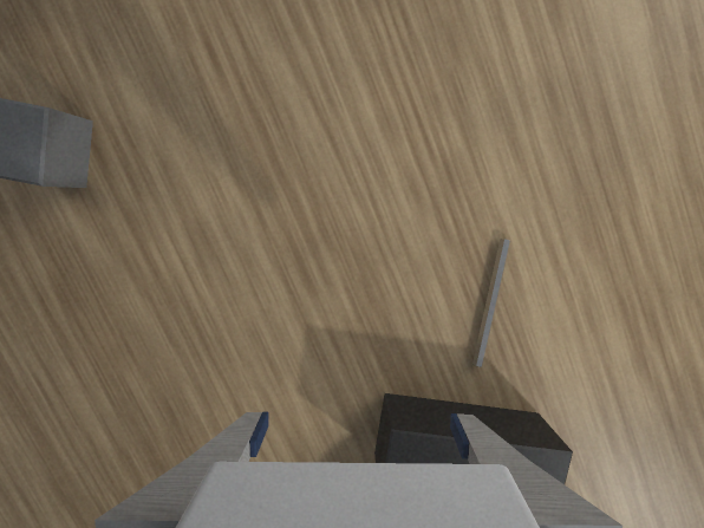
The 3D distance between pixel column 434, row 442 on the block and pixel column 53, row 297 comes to 21.8 centimetres.
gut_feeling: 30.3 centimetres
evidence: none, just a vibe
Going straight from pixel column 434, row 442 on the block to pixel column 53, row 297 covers 21.8 centimetres.
